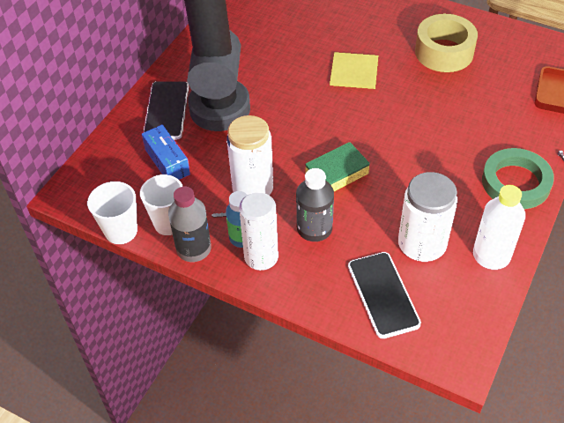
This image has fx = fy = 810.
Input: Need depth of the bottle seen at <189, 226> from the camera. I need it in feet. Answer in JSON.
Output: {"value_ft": 4}
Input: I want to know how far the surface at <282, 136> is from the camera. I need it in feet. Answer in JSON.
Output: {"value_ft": 4.7}
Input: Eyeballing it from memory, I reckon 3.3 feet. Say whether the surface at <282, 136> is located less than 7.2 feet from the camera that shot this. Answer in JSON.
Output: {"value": true}
